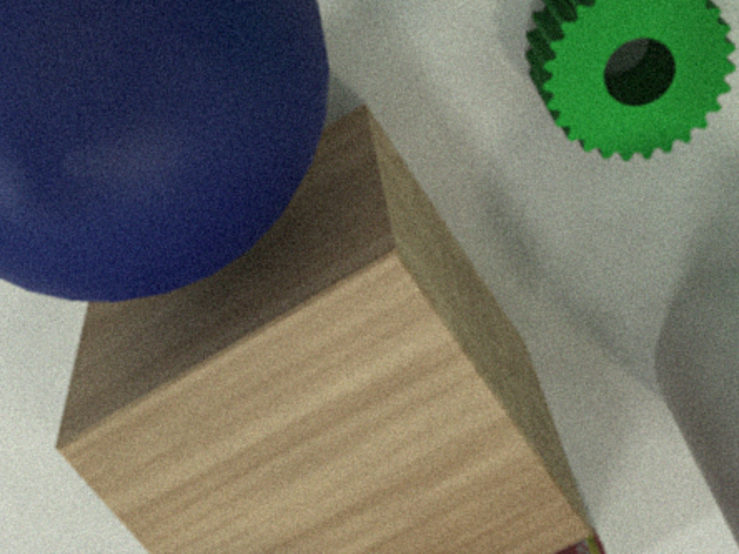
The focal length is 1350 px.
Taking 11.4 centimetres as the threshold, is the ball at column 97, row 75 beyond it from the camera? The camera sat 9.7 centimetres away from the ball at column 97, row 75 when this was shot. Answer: No.
